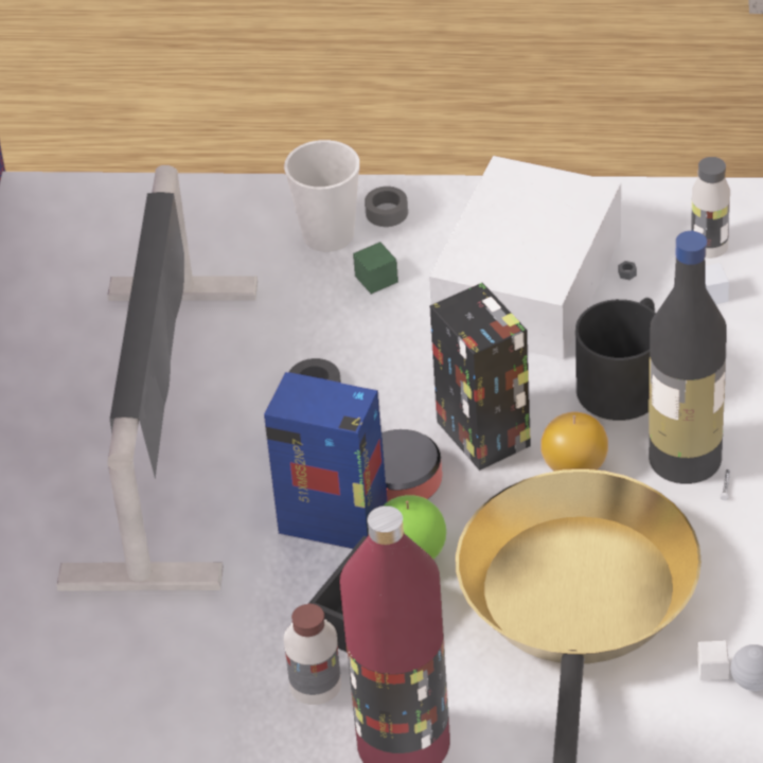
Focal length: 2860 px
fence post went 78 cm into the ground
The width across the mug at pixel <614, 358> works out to 8 cm.
